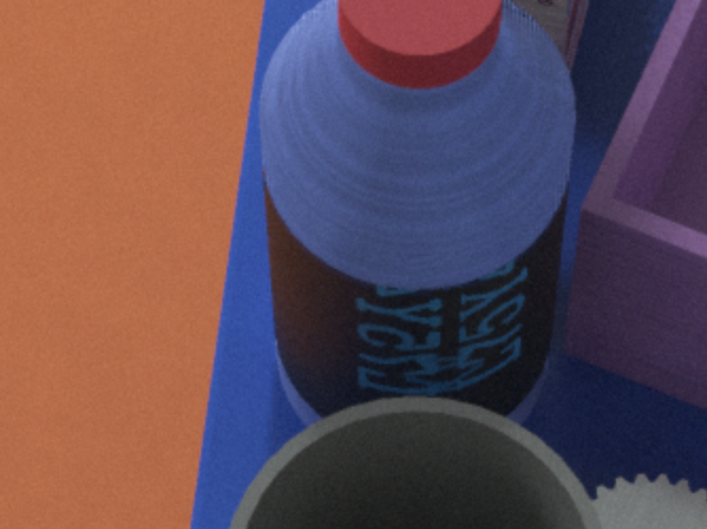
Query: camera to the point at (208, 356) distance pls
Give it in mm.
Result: 1692 millimetres
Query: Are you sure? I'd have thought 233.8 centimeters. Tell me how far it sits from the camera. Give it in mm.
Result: 1692 millimetres
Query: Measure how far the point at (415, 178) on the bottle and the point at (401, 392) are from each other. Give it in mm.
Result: 85 millimetres
